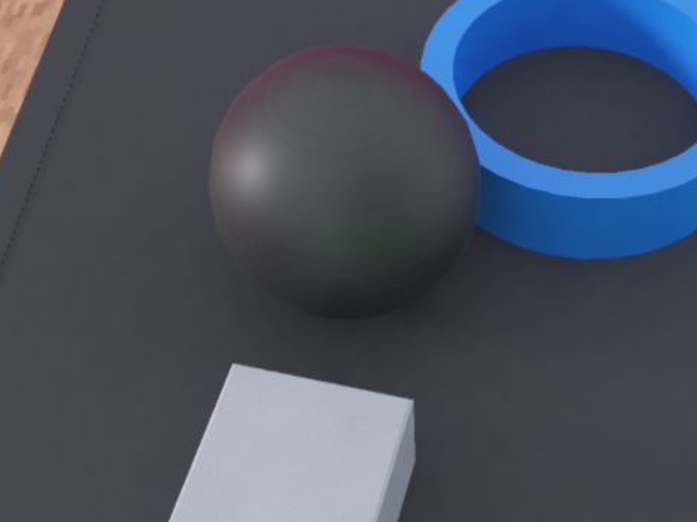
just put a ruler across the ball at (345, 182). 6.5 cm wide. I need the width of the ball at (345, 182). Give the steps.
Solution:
Physical size = 6.5 cm (your figure)
No estimate is needed, so the answer is 6.5 cm.
